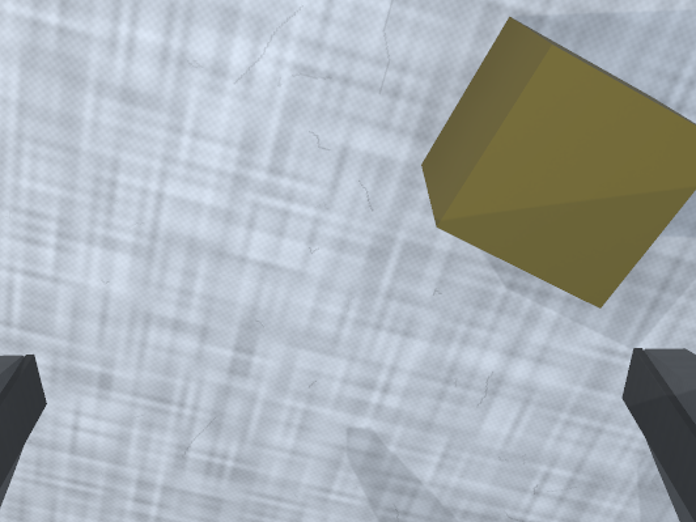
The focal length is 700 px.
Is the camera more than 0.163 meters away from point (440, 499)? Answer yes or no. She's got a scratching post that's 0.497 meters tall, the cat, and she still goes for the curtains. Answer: Yes
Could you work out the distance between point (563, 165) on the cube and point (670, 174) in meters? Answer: 0.021 meters
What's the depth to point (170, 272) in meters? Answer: 0.197 meters
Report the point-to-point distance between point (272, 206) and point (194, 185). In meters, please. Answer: 0.022 meters
